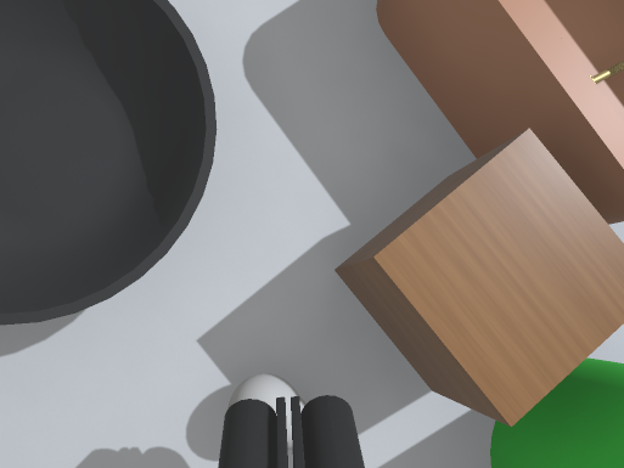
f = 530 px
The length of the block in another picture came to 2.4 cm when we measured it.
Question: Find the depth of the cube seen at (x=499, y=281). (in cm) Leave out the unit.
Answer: 13.3

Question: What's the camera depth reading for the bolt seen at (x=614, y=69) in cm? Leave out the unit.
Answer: 19.6

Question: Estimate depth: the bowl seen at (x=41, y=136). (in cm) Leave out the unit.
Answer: 16.9

